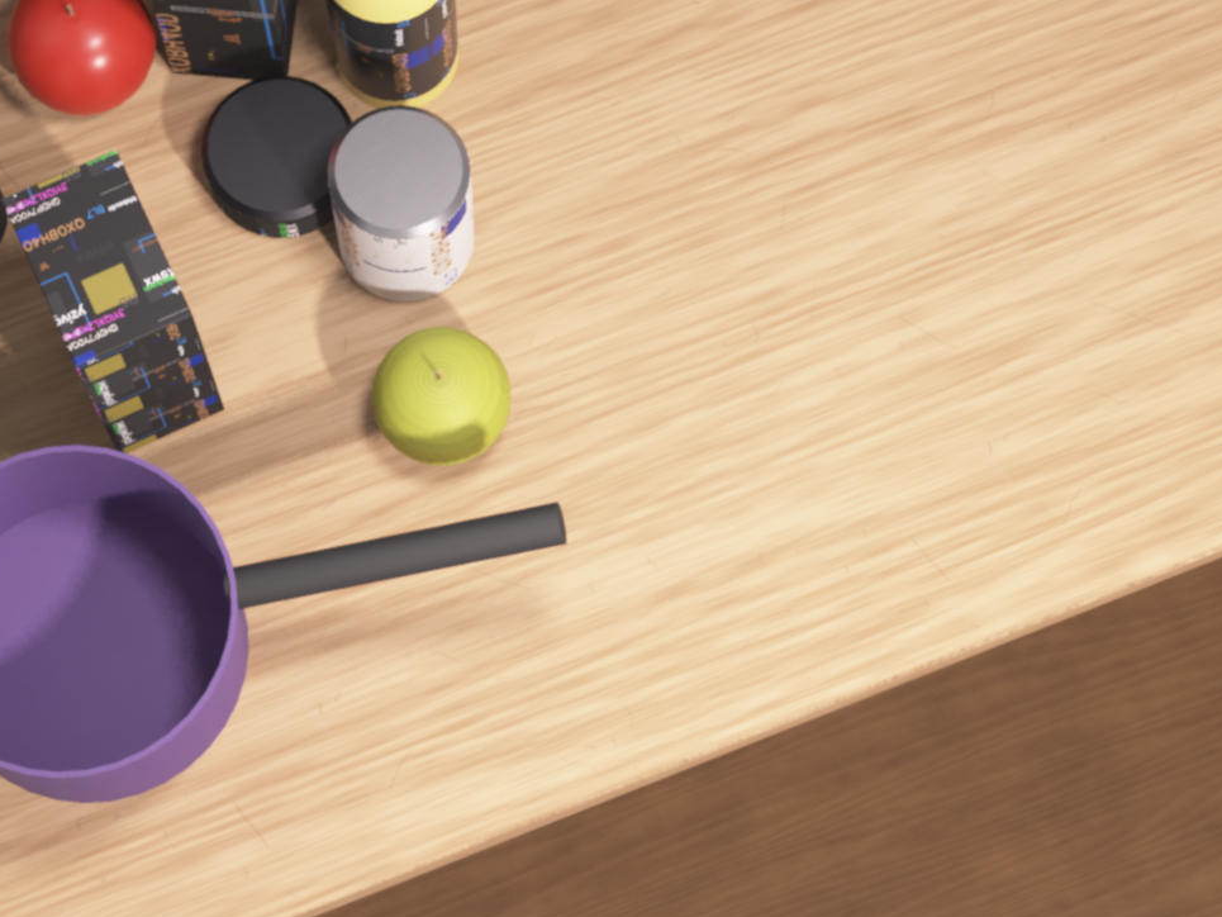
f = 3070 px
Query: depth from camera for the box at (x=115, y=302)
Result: 1.5 metres
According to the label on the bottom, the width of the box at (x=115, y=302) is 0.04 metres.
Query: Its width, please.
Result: 0.04 metres
